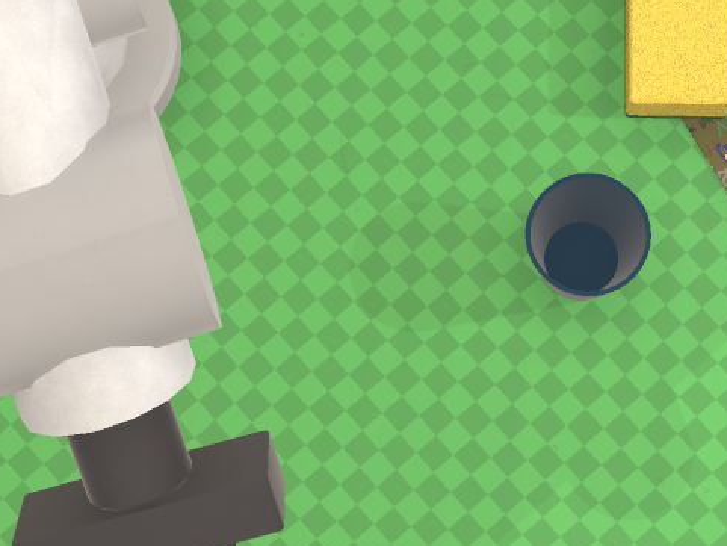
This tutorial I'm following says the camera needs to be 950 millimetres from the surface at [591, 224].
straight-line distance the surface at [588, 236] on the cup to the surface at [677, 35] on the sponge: 136 millimetres
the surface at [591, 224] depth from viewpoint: 1429 millimetres
